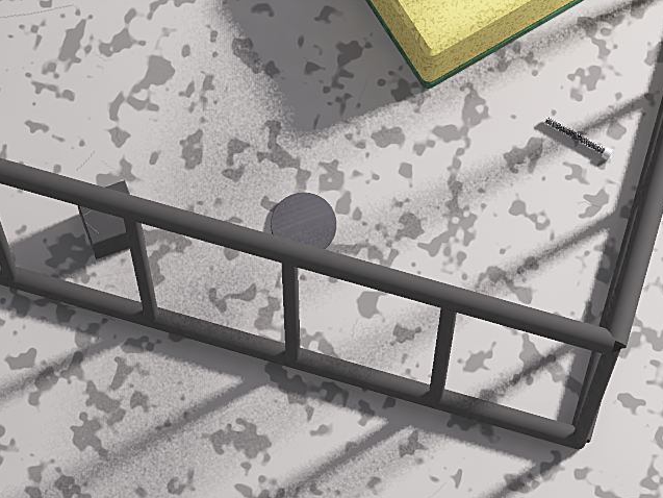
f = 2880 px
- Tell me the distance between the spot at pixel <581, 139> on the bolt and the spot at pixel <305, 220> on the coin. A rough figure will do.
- I'd say 10 centimetres.
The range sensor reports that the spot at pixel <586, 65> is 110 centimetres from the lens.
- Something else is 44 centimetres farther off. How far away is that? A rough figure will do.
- That comes to 154 centimetres.
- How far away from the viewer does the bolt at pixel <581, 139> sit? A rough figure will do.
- 109 centimetres.
